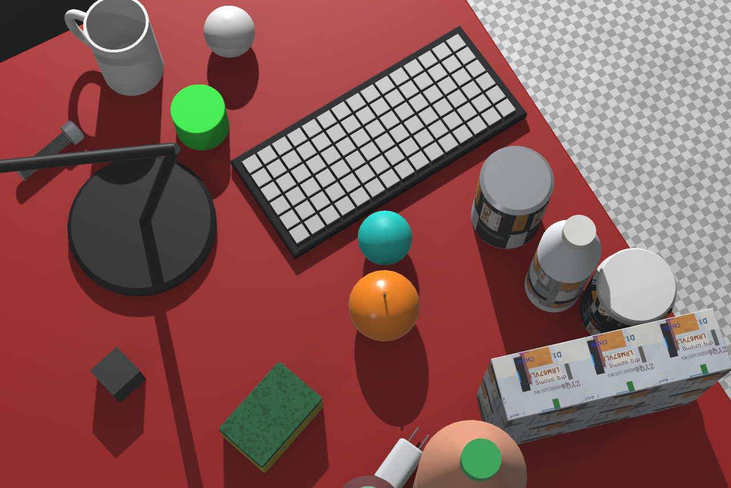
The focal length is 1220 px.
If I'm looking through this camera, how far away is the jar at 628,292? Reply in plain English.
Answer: The jar at 628,292 is at a depth of 46 in.
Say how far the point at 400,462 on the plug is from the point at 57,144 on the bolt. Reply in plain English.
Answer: The 3D distance between the point at 400,462 on the plug and the point at 57,144 on the bolt comes to 20 in.
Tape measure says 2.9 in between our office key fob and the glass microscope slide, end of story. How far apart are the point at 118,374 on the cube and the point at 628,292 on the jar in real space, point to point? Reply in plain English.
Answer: From the point at 118,374 on the cube to the point at 628,292 on the jar it is 20 in.
